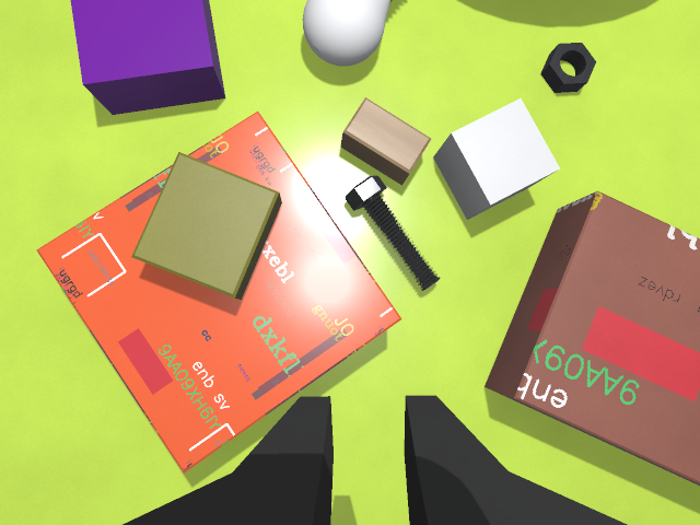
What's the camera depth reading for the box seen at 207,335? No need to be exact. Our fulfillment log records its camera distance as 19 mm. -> I think there's been a mix-up: it looks like 19cm, not 19 mm.
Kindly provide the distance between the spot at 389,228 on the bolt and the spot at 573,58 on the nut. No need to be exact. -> roughly 12cm
